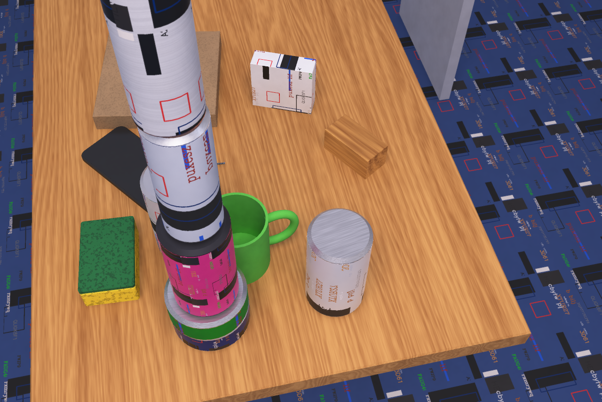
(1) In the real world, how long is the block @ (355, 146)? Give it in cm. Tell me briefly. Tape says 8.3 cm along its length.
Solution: I'll go with the given 8.3 cm.
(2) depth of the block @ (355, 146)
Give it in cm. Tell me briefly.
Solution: It's 86.8 cm away.
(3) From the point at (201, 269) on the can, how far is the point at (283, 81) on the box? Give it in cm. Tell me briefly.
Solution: I get 37.3 cm.
